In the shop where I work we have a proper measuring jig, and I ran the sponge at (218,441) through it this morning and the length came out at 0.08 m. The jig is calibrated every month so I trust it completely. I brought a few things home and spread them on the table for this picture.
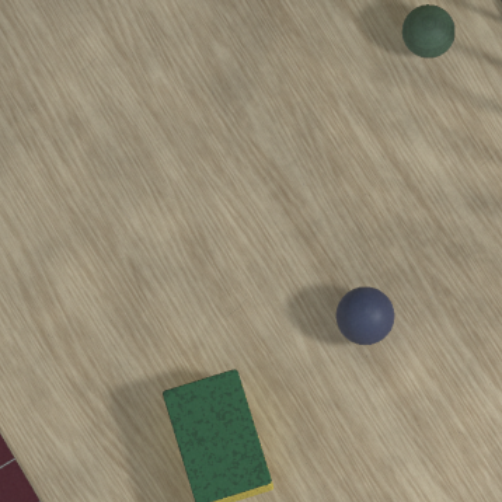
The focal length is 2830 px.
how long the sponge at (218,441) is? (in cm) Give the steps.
Real size = 8.0 cm (from the question)
No estimate is needed, so the answer is 8.0 cm.
